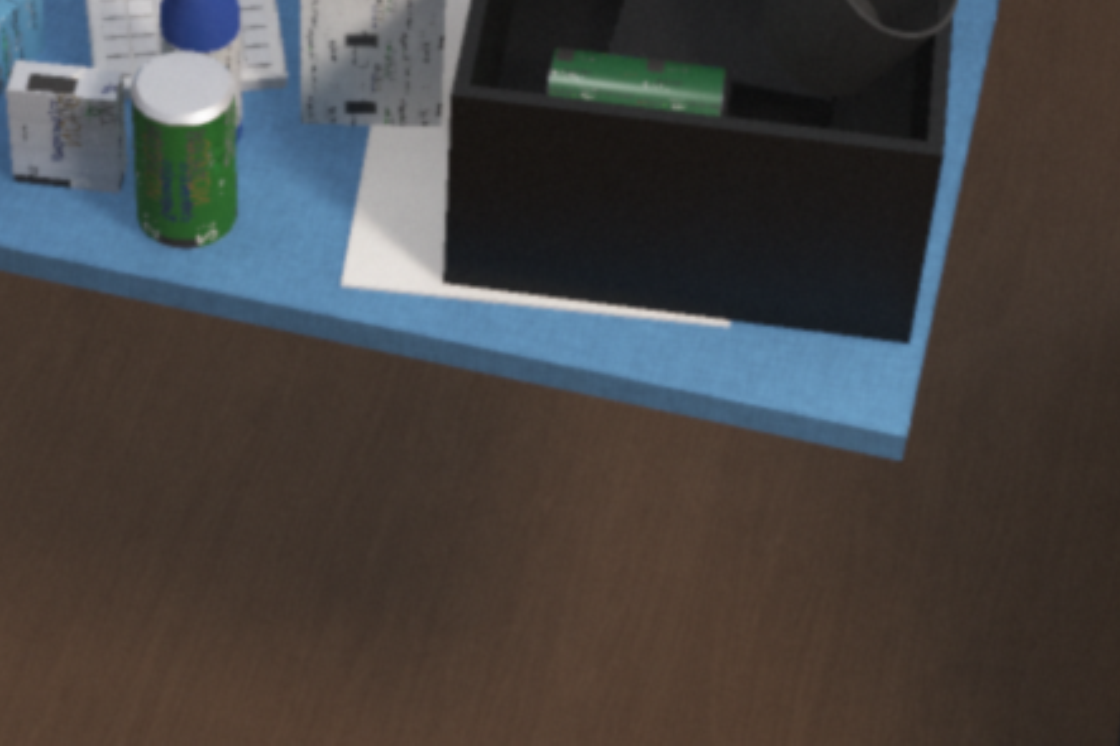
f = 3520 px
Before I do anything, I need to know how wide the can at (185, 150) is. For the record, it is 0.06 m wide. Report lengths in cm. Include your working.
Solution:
Physical size: about 6.0 cm (as stated)
Answer: 6.0 cm
